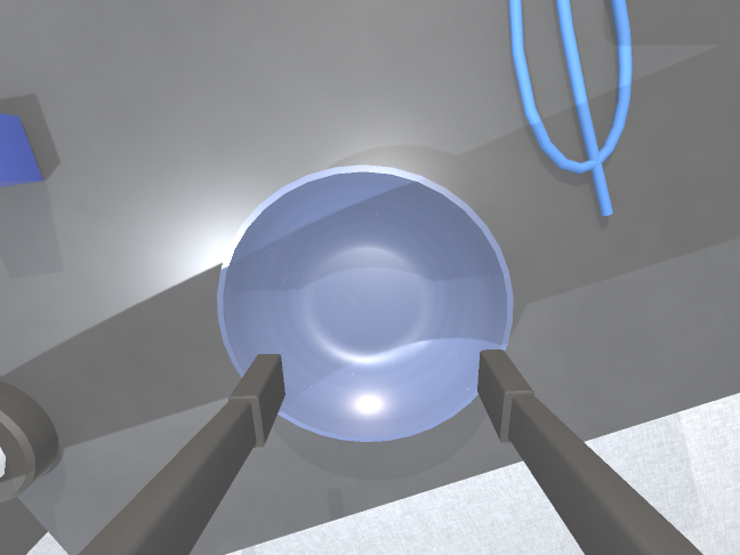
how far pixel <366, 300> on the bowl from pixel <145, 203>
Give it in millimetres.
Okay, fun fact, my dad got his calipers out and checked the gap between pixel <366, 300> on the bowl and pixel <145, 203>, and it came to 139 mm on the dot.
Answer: 139 mm
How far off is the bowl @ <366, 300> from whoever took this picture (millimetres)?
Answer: about 209 mm
